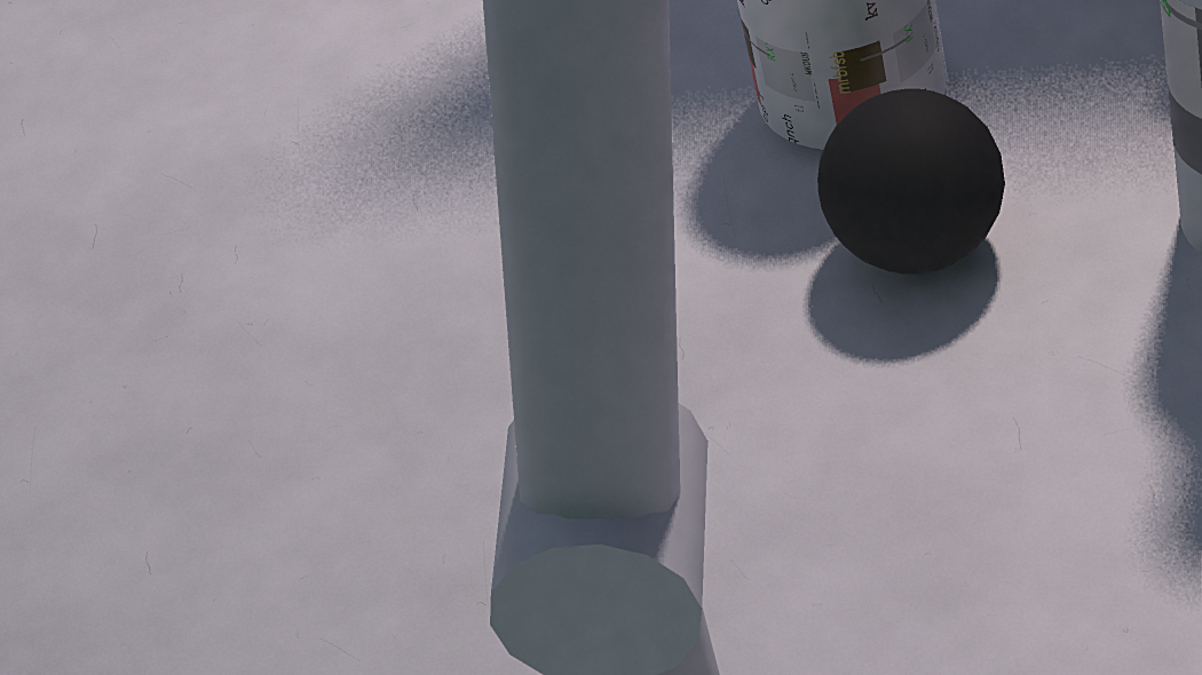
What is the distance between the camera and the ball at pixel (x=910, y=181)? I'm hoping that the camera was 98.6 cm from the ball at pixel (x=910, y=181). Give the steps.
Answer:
True size: about 6.5 cm
Opposite edges: (845, 247), (976, 116)
Size in pixels = sqrt((976 - 845)^2 + (247 - 116)^2) = 185 px
Focal length: about 3020 px
Depth = focal length * true size / size in pixels = 3020 * 6.5 / 185 = 106.1 cm
